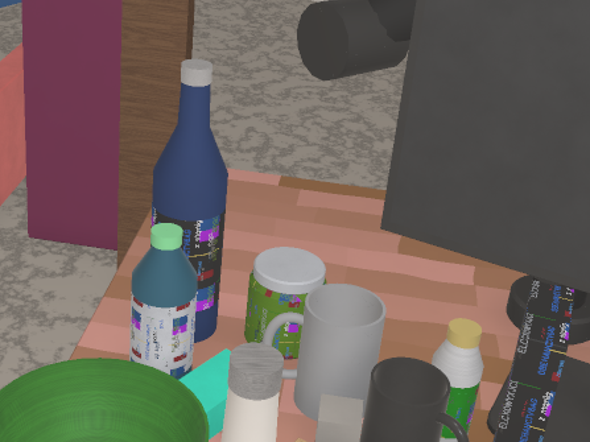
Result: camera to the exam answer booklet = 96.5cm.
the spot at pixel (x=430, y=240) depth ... 102.2cm.
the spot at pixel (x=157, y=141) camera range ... 216cm.
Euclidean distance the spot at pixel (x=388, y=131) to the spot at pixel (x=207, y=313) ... 231.3cm.
